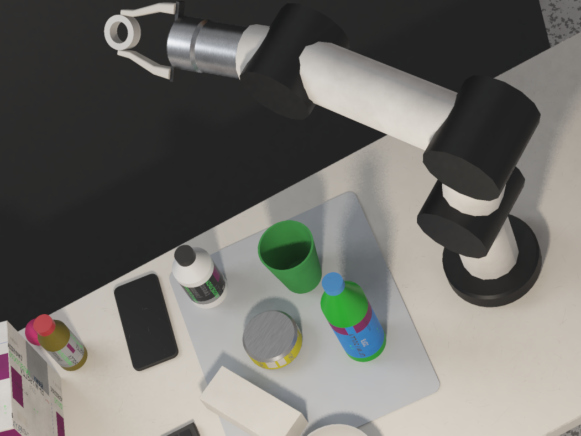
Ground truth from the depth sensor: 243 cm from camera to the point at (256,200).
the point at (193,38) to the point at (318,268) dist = 29 cm.
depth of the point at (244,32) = 174 cm.
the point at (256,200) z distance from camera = 243 cm.
